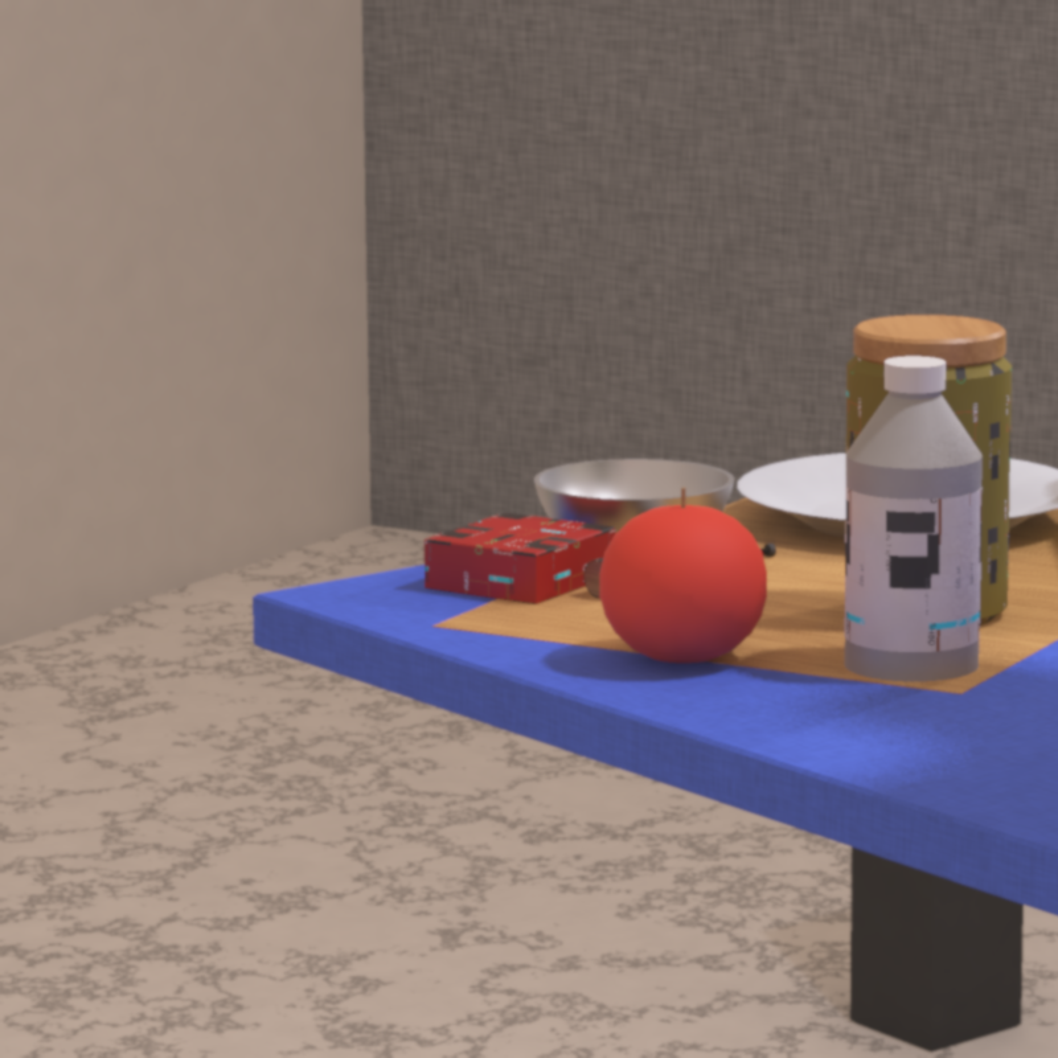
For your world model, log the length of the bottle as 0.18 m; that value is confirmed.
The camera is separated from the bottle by 2.29 m.
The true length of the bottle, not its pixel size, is 0.18 m.
